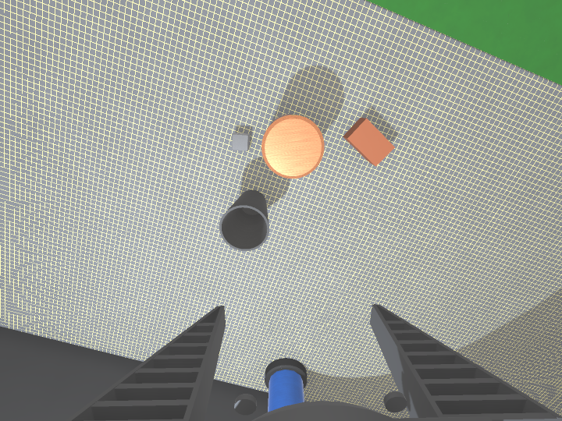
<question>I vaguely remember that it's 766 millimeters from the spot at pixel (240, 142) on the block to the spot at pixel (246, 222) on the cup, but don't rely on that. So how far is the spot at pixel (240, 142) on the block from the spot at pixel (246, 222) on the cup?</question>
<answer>~124 millimeters.</answer>
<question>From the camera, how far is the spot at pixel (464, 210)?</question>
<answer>~459 millimeters.</answer>
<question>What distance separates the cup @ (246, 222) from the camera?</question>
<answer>~432 millimeters.</answer>
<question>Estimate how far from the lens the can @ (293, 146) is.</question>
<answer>~315 millimeters.</answer>
